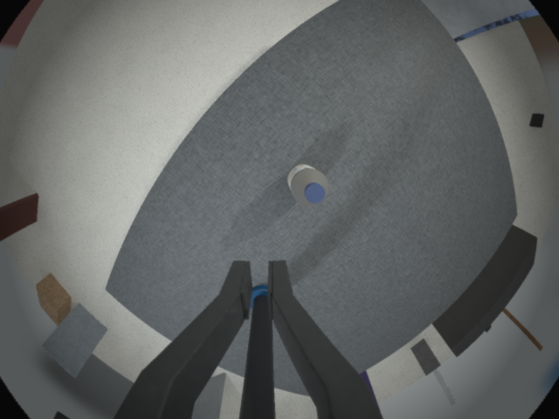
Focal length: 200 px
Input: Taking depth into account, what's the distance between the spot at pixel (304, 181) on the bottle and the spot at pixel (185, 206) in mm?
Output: About 295 mm.
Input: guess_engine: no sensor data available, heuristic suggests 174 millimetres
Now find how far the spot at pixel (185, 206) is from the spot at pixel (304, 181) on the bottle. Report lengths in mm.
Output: I'd say 295 mm.
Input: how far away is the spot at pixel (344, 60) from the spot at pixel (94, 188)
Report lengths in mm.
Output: I get 1640 mm.
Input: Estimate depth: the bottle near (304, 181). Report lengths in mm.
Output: Somewhere near 316 mm.
